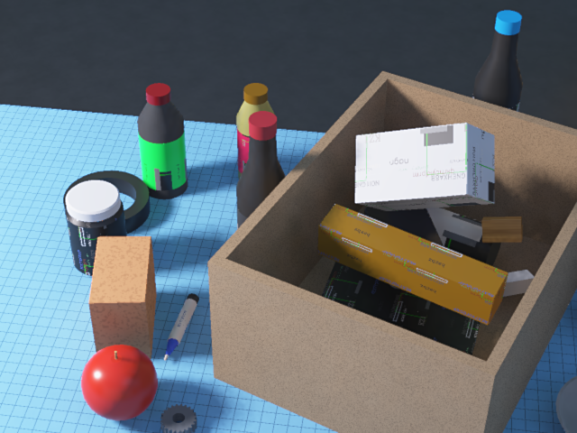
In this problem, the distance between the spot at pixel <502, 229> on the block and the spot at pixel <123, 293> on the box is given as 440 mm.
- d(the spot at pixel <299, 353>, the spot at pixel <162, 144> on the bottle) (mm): 397
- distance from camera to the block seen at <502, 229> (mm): 1265
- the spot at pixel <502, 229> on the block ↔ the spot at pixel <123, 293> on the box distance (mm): 440
